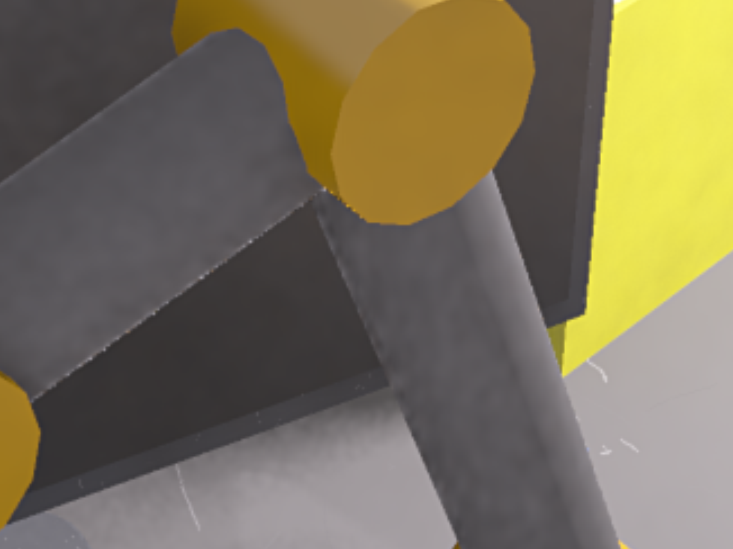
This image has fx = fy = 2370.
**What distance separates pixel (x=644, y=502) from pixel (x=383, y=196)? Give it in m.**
0.421

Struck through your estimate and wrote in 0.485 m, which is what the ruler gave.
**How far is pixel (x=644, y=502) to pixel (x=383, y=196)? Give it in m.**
0.485

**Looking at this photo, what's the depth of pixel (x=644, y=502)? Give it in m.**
1.076

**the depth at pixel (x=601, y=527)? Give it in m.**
0.8

